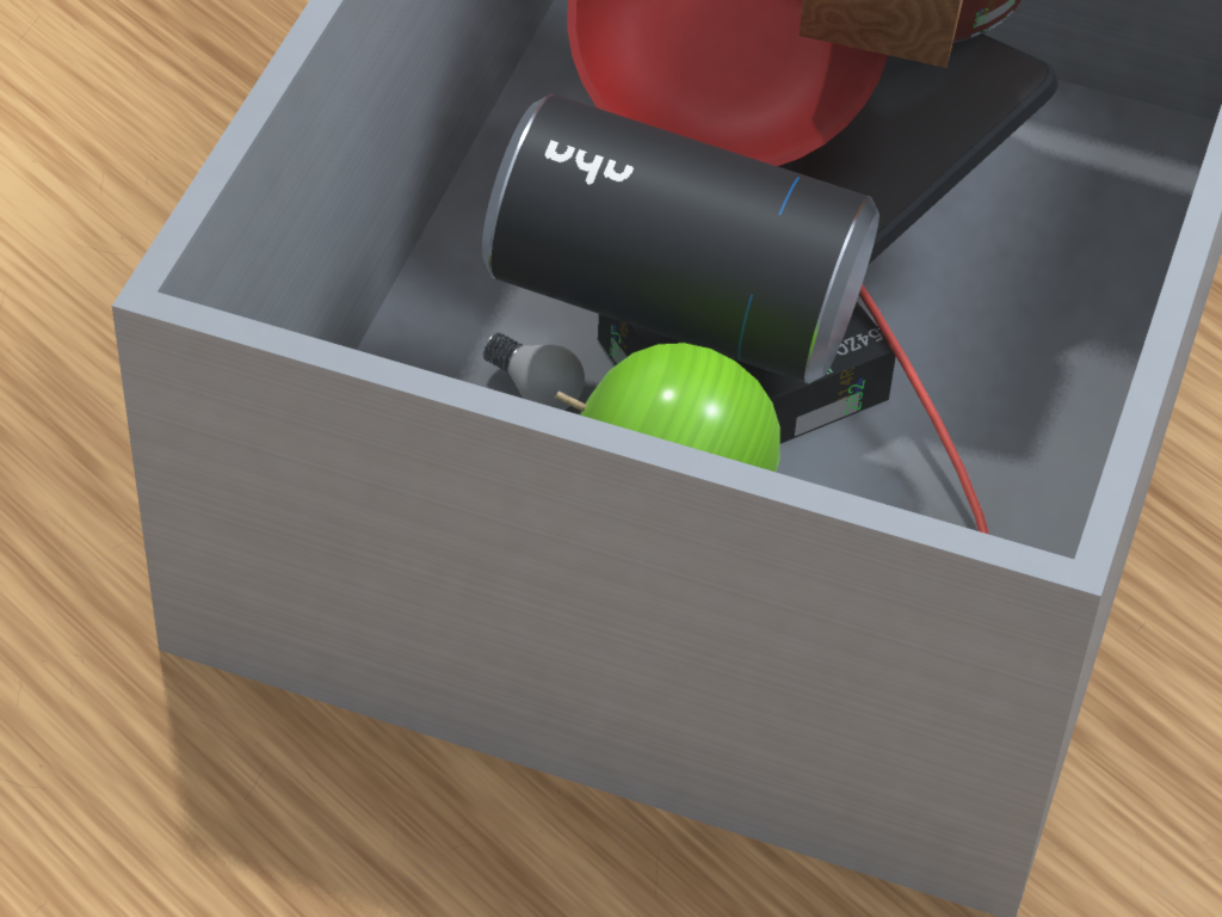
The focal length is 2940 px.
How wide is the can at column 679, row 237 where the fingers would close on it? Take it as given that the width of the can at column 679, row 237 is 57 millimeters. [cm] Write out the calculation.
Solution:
Actual size ≈ 5.7 cm, as given
No estimate is needed, so the answer is 5.7 cm.
